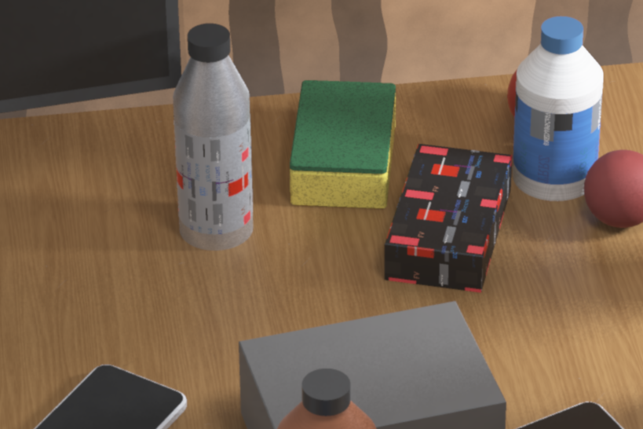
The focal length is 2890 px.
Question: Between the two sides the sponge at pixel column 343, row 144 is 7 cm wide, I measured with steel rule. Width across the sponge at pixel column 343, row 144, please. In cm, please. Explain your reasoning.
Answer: Physical span ≈ 7.0 cm (given)
No estimate is needed, so the answer is 7.0 cm.
